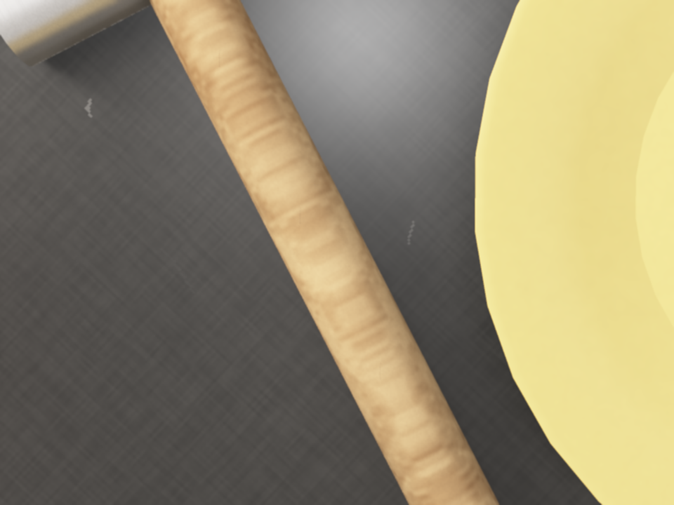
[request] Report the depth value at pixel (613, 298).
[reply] 24.7 cm, roughly.
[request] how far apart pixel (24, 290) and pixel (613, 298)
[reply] The distance is about 19 cm.
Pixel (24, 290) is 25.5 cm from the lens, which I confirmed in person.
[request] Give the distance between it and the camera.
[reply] The camera is 25.5 cm from pixel (24, 290).
